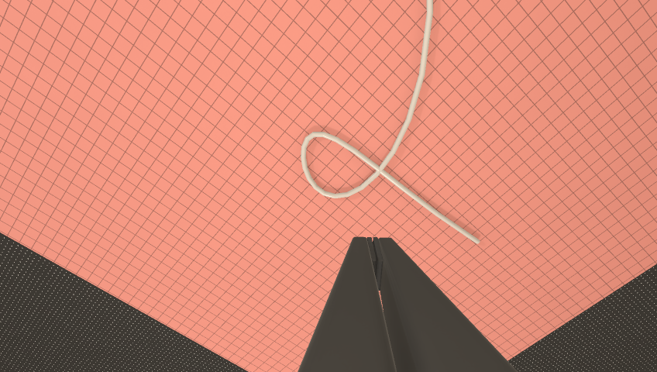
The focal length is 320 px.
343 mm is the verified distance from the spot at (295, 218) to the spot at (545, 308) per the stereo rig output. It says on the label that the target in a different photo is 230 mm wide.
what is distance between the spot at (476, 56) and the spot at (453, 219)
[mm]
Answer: I get 172 mm.
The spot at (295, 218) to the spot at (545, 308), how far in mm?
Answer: It comes to 343 mm.
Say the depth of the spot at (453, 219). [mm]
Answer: The camera is 360 mm from the spot at (453, 219).
